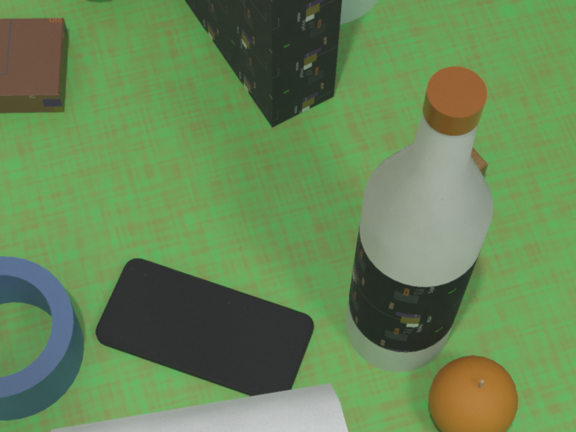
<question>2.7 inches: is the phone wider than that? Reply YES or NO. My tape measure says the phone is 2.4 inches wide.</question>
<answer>NO</answer>
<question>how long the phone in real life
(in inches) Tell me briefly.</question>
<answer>Along its longest axis, the phone measures 4.9 inches.</answer>
